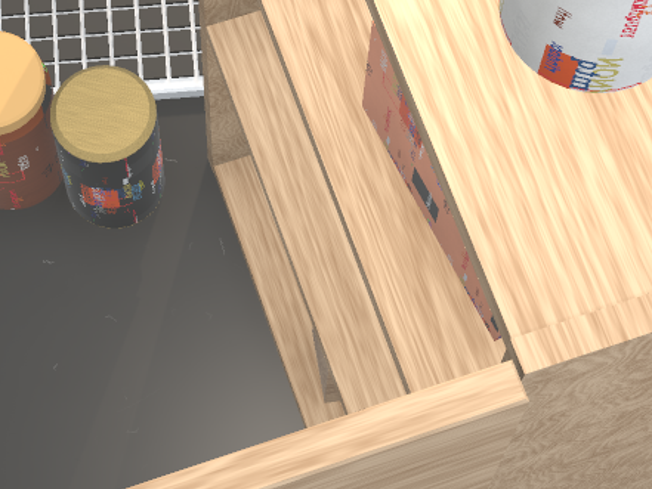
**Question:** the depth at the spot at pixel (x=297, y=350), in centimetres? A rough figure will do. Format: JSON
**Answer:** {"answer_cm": 124}

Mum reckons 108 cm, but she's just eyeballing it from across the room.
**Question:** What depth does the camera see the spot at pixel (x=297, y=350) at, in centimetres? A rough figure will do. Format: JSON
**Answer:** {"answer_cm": 124}

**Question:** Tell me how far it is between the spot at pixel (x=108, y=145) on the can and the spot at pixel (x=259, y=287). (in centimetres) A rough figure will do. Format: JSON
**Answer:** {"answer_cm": 15}

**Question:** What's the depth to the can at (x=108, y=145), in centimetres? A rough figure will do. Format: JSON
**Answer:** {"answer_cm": 117}

